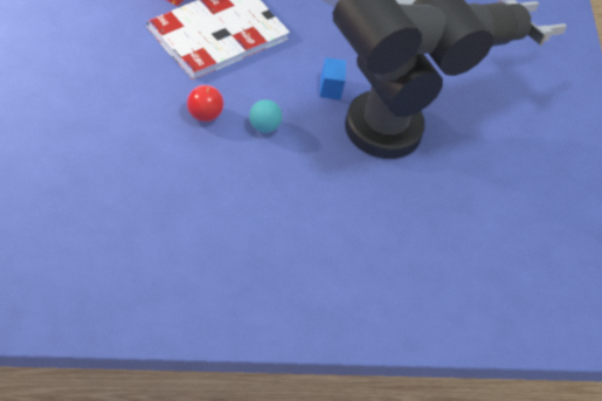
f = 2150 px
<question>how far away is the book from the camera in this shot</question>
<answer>3.83 m</answer>
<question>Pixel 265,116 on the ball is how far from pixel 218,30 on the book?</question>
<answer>0.24 m</answer>
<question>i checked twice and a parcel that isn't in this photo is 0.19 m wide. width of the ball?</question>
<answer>0.05 m</answer>
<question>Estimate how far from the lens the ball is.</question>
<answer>3.68 m</answer>
